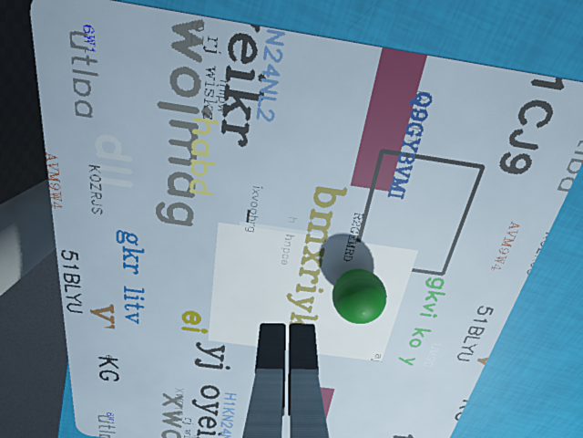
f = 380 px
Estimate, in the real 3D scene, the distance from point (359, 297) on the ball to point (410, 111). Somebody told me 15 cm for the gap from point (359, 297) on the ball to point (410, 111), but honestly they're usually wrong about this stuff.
Somewhere around 12.7 cm.
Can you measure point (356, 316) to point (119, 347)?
Somewhere around 20.7 cm.
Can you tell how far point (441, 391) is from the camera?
That's 34.8 cm.
